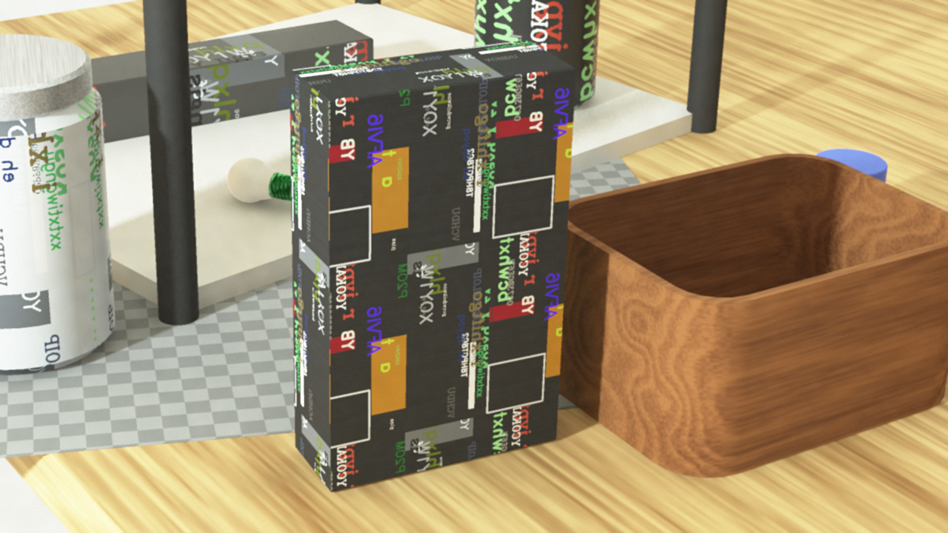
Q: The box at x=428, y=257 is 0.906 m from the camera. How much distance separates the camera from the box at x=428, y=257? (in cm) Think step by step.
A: Distance from the camera: about 90.6 cm (your figure)
No estimate is needed, so the answer is 90.6 cm.
